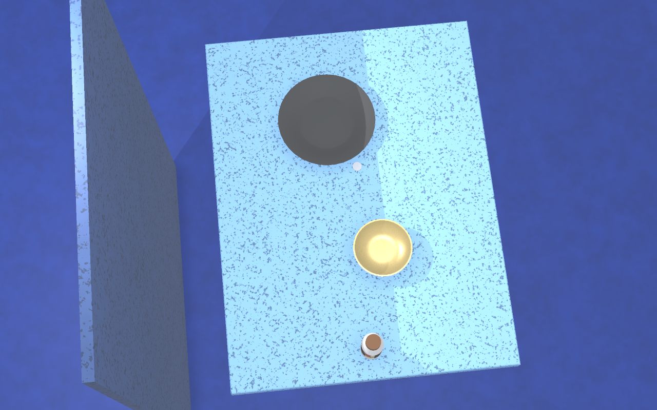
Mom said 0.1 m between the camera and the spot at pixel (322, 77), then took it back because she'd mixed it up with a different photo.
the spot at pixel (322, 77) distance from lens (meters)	2.2
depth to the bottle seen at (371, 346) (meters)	1.9
